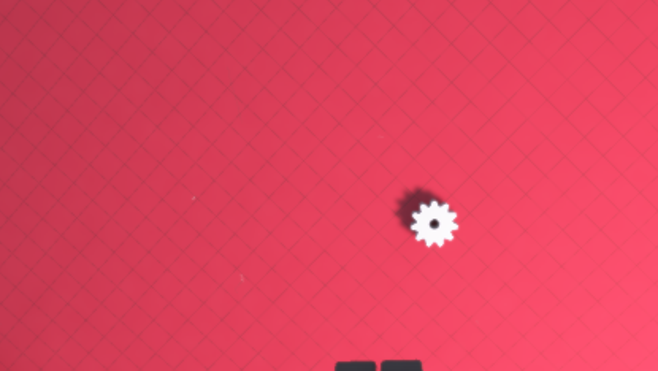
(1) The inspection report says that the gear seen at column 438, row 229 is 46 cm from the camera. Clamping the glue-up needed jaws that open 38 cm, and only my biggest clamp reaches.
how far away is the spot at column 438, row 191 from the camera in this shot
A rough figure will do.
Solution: It's 47 cm away.
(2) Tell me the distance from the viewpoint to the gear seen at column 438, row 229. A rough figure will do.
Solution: The answer is 46 cm.
